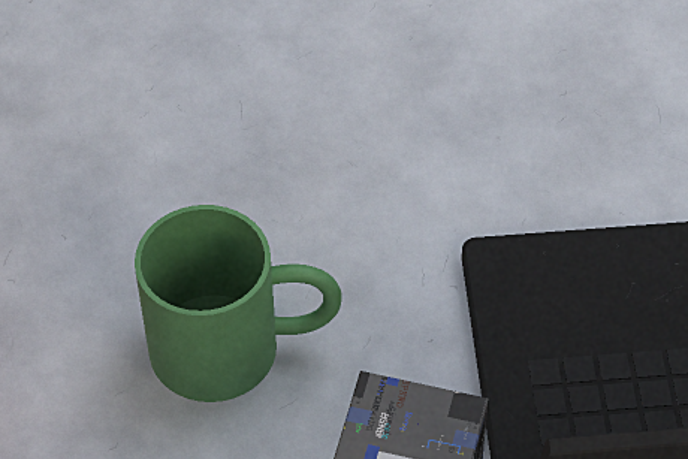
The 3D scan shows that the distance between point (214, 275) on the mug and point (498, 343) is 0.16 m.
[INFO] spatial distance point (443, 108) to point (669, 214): 0.15 m
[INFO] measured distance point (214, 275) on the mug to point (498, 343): 0.16 m
